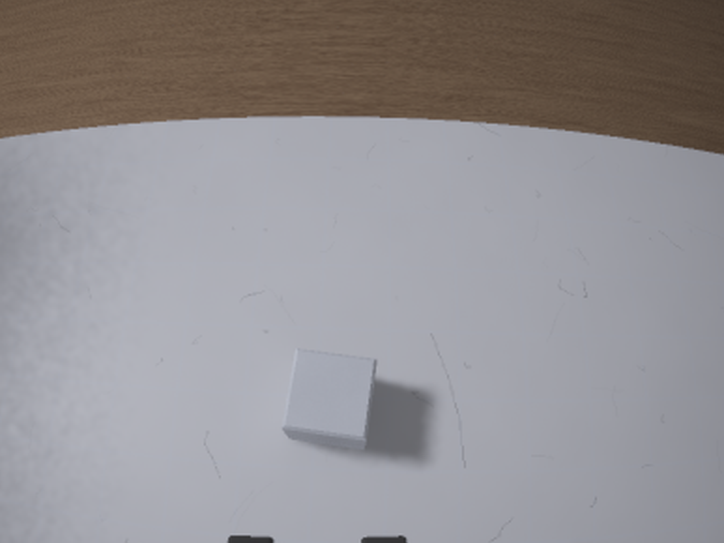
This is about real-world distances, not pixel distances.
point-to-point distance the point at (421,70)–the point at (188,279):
1012 mm
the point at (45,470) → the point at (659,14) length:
1712 mm
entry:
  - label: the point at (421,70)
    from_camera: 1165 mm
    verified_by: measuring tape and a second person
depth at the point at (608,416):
233 mm
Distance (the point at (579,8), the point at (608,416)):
1423 mm
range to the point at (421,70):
1165 mm
